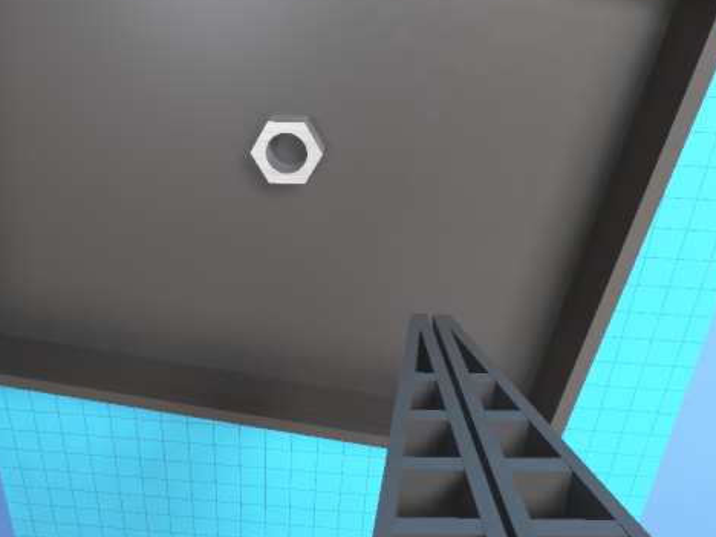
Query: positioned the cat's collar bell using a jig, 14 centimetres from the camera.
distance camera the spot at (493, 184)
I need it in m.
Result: approximately 0.197 m
